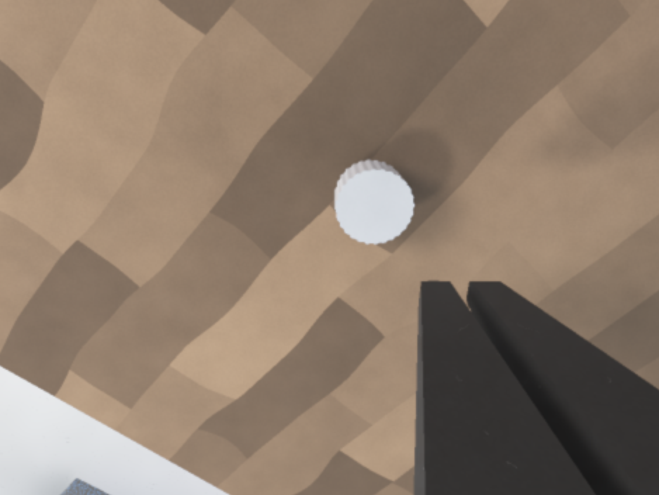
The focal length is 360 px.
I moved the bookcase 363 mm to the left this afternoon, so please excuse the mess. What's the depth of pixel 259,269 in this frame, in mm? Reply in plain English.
Its depth is about 152 mm.
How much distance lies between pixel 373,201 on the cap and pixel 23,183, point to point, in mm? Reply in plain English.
Roughly 135 mm in a straight line.
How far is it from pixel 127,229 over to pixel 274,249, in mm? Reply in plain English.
approx 60 mm
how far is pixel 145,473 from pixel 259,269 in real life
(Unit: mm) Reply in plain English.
It's about 1636 mm.
